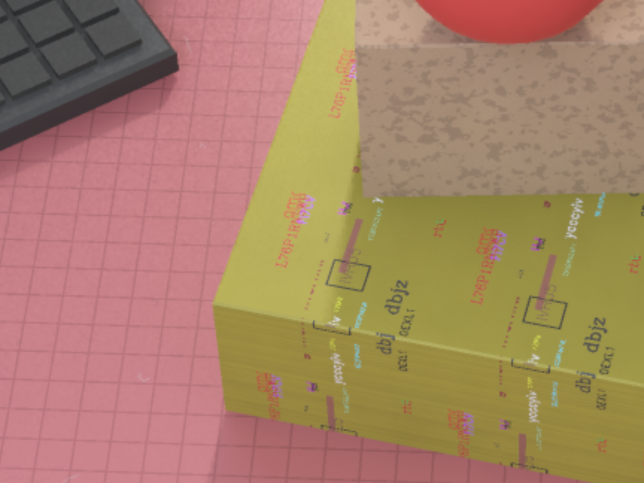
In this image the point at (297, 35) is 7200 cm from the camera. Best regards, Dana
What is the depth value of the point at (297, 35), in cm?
I think there's been a mix-up: it looks like 114.5 cm, not 7200 cm.
